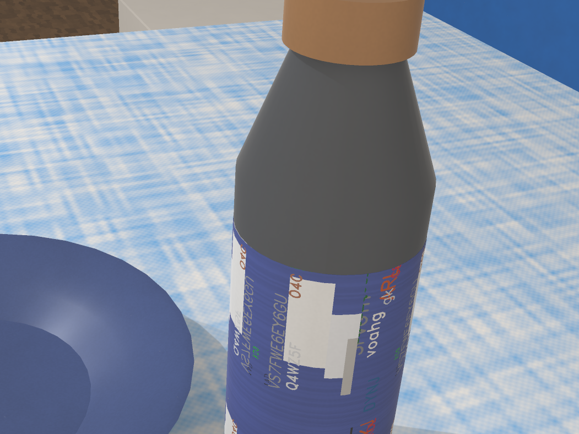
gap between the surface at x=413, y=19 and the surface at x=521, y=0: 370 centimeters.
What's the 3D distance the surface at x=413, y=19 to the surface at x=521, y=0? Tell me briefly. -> According to the information above, 370 centimeters.
